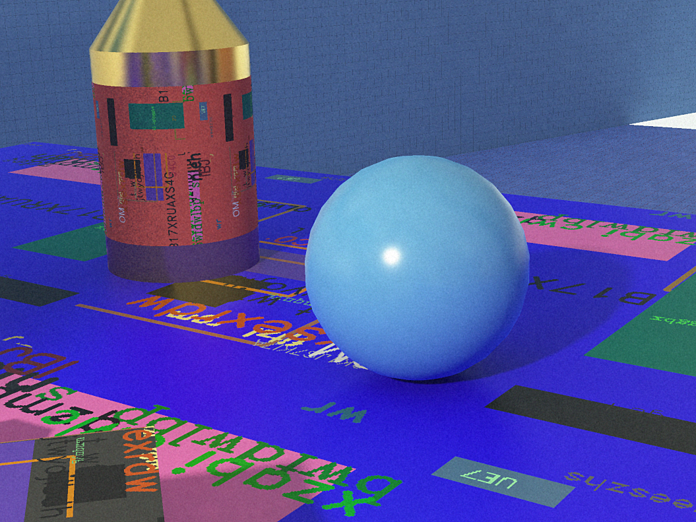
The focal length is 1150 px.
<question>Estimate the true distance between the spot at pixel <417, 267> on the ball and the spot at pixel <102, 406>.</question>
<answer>That's roughly 10.1 cm.</answer>
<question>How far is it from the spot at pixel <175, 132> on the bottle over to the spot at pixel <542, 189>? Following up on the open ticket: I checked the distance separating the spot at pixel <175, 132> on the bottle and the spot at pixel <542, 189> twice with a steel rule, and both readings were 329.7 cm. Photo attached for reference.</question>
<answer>You said it's 329.7 cm.</answer>
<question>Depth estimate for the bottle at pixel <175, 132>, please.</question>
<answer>The depth is 43.6 cm.</answer>
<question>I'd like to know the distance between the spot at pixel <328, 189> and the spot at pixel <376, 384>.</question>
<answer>I get 28.6 cm.</answer>
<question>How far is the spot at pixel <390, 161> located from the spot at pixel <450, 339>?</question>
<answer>It comes to 5.5 cm.</answer>
